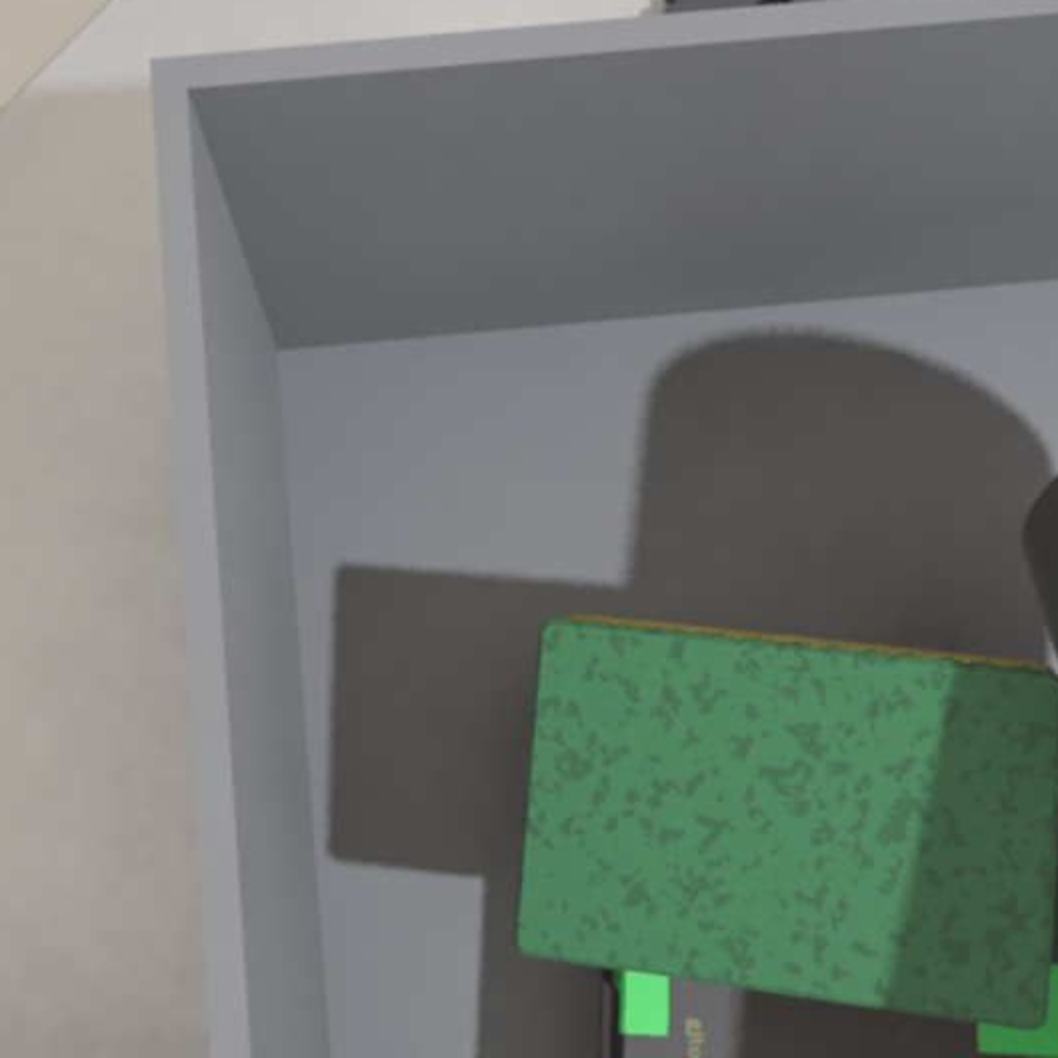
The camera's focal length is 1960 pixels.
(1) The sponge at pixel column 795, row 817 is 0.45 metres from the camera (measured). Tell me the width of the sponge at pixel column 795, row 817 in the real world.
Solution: 0.08 metres
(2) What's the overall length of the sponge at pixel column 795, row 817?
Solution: 0.121 metres
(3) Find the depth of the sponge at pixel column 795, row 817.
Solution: 0.45 metres
